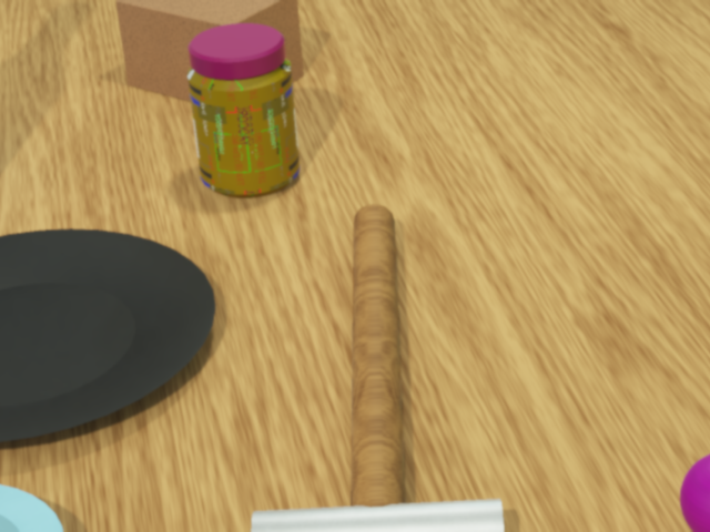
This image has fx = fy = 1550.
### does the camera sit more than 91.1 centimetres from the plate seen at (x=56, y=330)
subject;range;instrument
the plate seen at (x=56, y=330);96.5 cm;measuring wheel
yes

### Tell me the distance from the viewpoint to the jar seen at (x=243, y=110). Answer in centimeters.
106.8 centimetres

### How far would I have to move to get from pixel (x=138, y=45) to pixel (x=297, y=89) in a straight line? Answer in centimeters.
13.4 centimetres

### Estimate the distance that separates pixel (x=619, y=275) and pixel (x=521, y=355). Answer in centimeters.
11 centimetres

